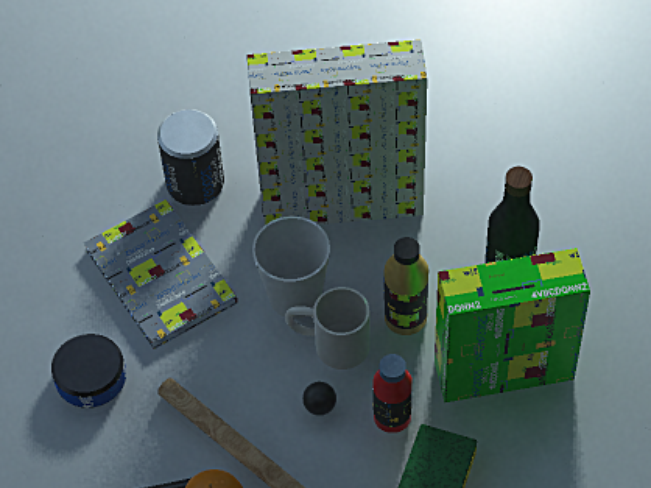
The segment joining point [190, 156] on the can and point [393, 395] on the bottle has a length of 0.4 meters.
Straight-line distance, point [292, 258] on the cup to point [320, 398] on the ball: 0.2 meters.
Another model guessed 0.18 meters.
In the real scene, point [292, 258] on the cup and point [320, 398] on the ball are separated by 0.2 meters, point to point.
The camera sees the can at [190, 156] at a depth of 2.18 meters.
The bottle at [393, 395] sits 2.01 meters from the camera.
